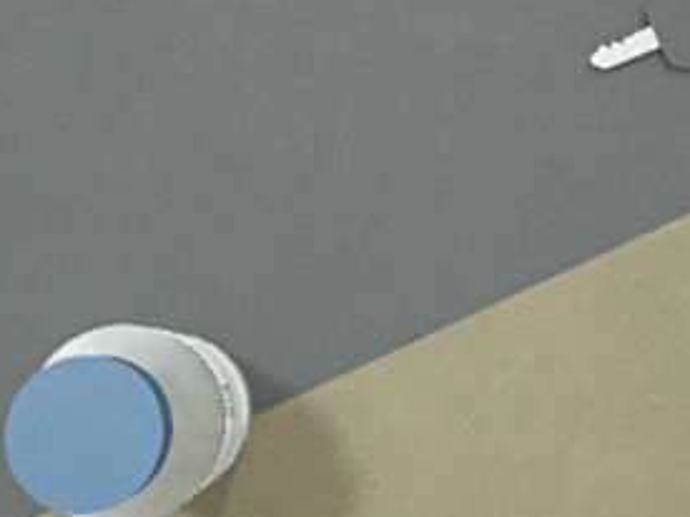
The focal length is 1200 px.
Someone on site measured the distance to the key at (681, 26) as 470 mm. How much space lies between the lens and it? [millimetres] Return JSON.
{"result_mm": 470}
